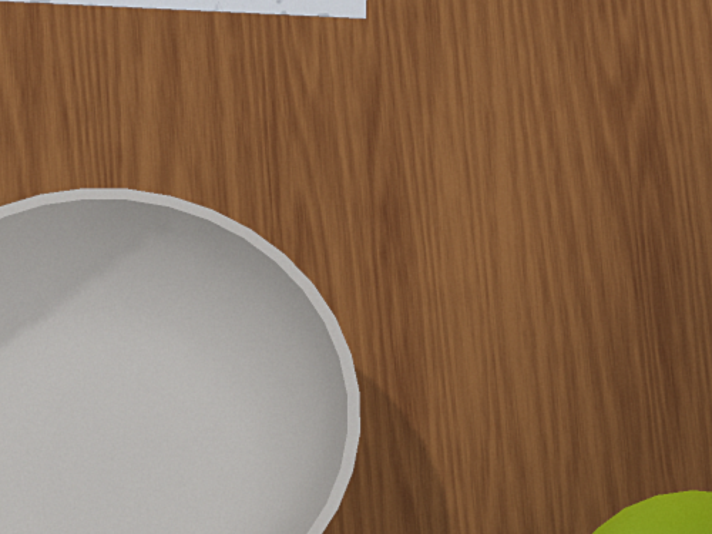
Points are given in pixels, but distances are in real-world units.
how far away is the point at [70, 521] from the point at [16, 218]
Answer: 0.08 m
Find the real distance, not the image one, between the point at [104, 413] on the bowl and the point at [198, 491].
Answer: 0.03 m
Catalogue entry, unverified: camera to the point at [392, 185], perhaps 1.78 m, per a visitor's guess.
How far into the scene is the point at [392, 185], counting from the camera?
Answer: 1.71 m
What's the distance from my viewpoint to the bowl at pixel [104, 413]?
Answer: 1.67 m
